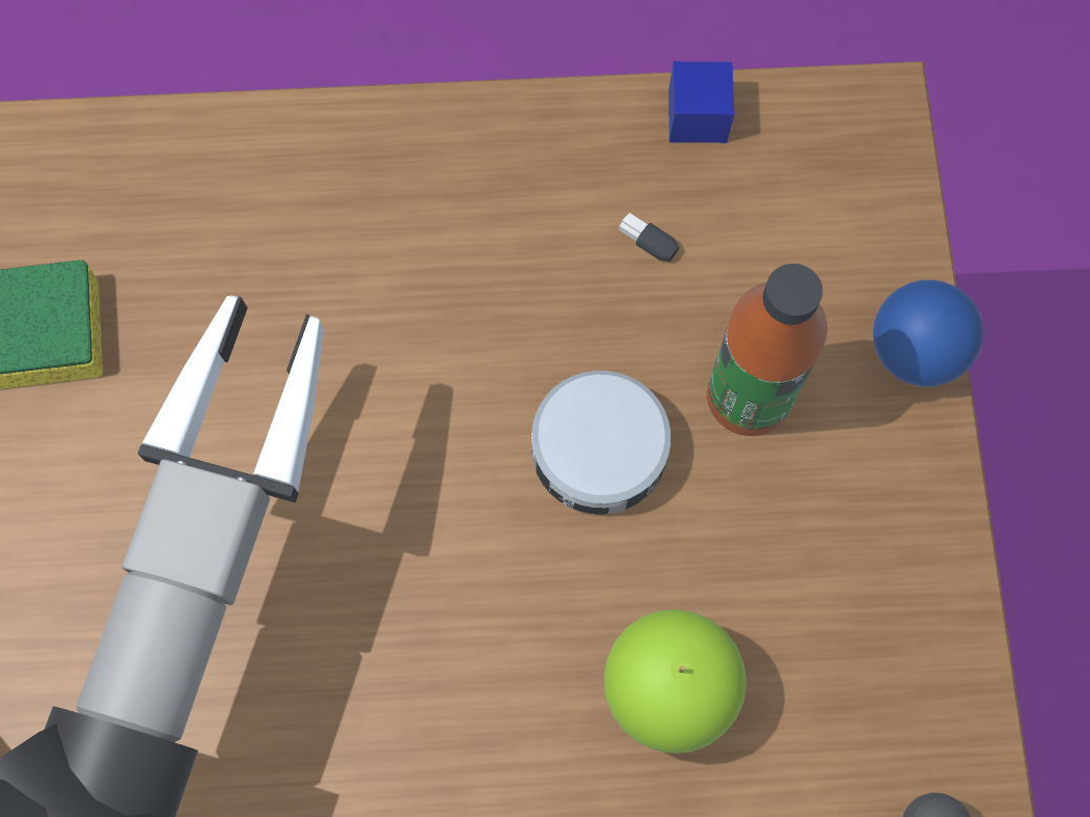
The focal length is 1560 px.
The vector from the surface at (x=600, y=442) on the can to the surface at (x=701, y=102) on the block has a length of 9.5 in.
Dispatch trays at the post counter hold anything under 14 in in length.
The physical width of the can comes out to 3.3 in.
